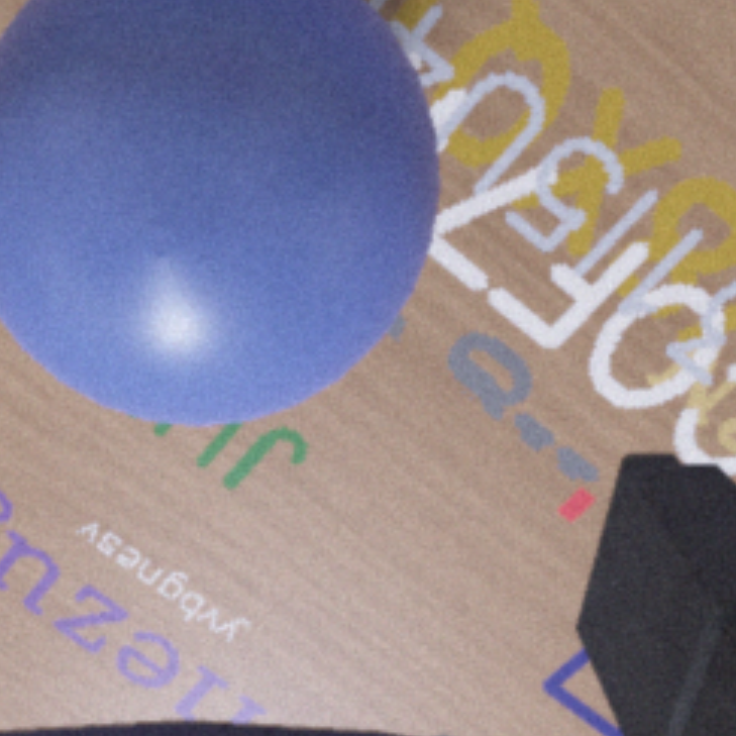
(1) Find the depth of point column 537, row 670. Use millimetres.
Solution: ~213 mm
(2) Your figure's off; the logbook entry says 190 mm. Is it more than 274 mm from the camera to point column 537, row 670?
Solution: no
